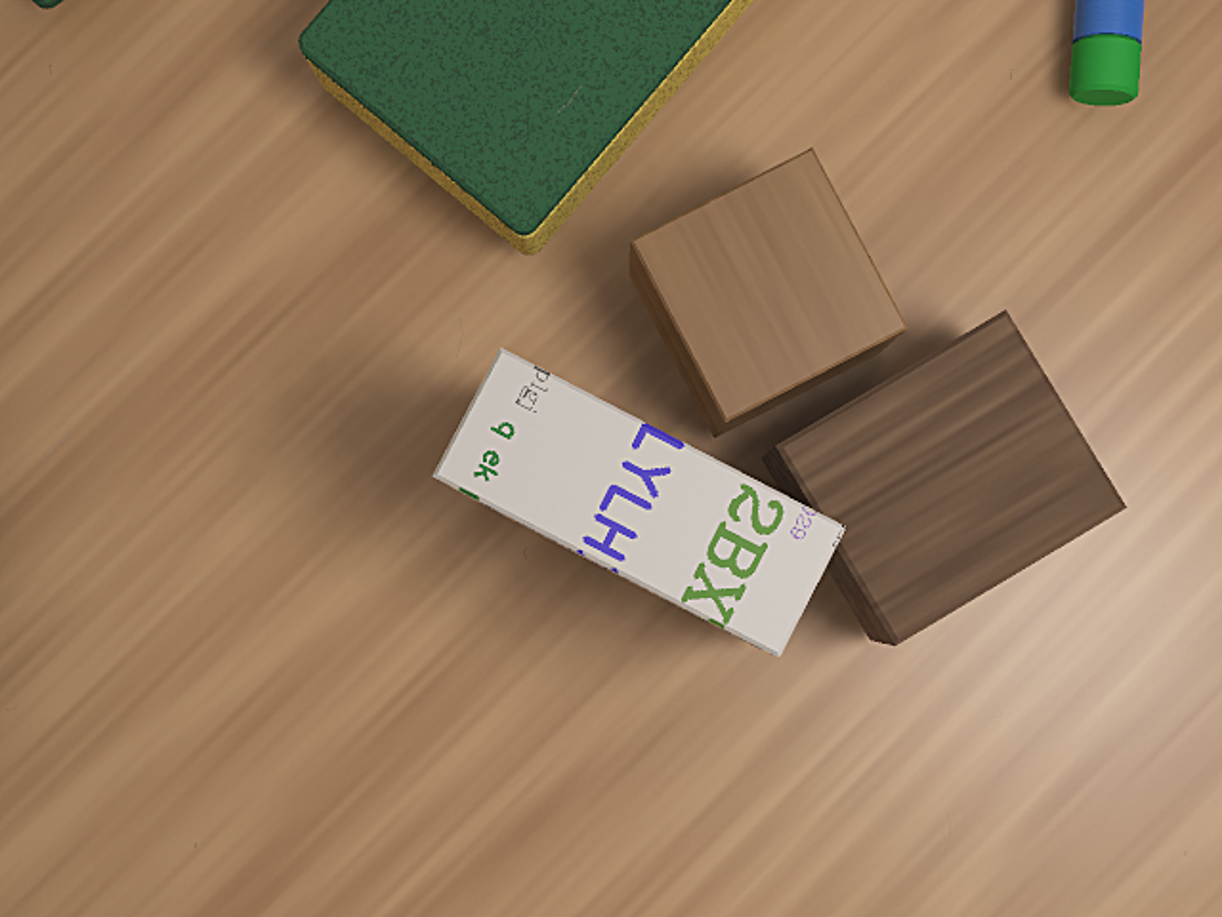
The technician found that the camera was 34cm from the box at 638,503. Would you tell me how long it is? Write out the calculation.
Depth = 34.0 cm (given)
Edge pixels: (467, 413), (812, 593)
Apparent size = sqrt((812 - 467)^2 + (593 - 413)^2) = 389 px
Focal length ≈ 1800 px
True size = depth * apparent size / focal length = 34.0 * 389 / 1800 = 7.3 cm
